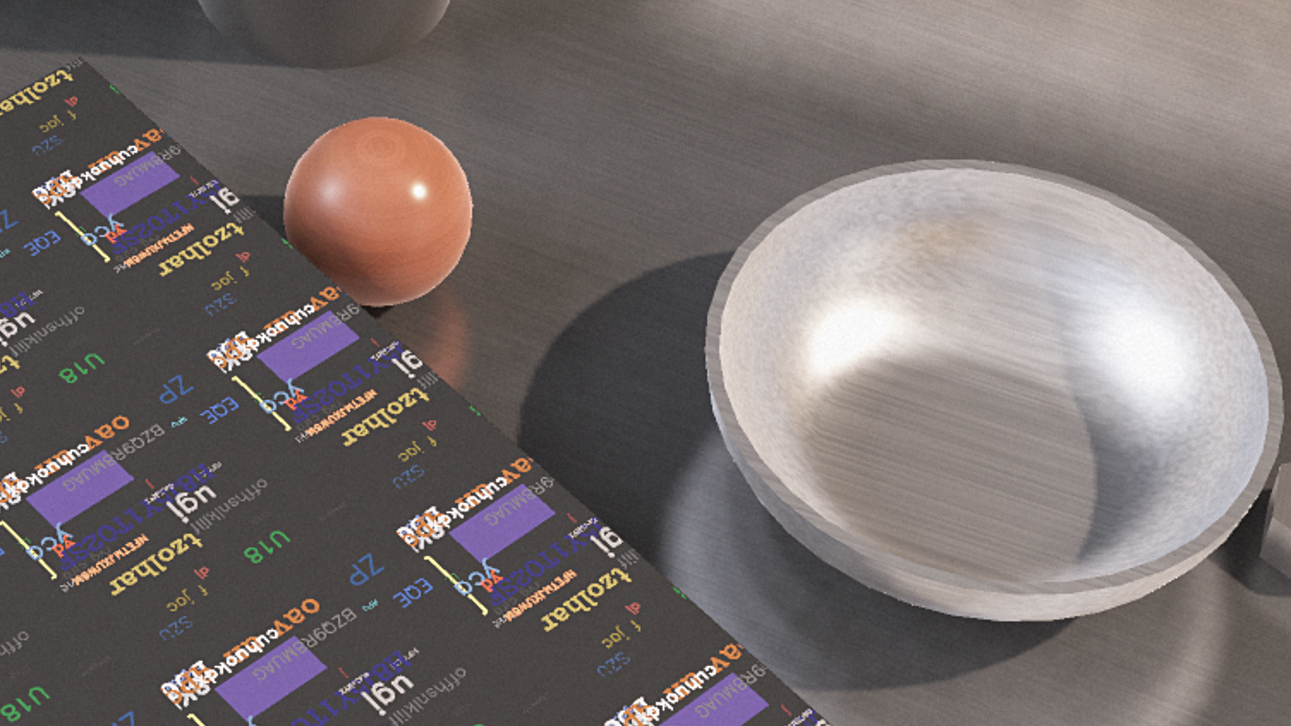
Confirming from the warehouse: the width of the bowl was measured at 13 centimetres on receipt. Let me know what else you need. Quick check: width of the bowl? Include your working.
Real size: about 13.0 cm (given)
Answer: 13.0 cm
